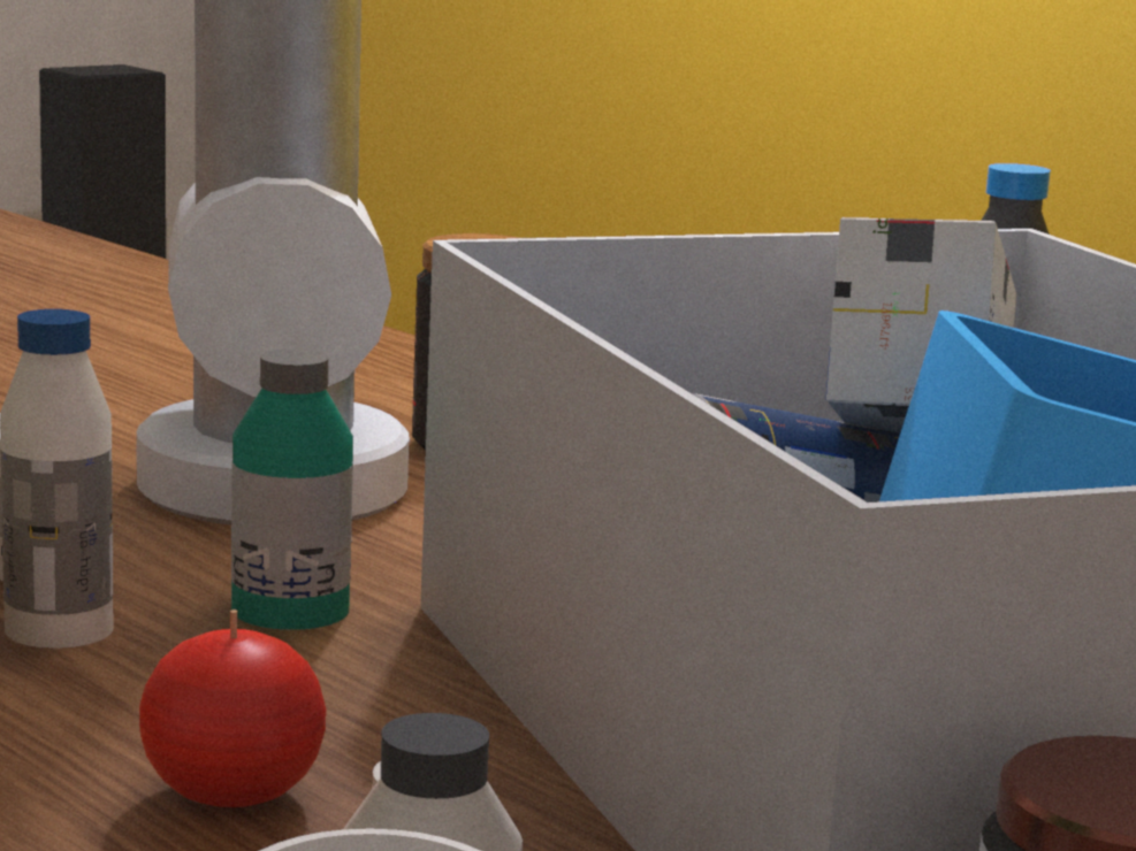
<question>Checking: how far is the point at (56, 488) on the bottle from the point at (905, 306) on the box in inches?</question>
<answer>14 inches.</answer>
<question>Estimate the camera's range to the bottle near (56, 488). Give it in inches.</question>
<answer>37.4 inches.</answer>
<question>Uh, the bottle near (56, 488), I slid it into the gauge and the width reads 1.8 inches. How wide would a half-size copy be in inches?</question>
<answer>0.9 inches.</answer>
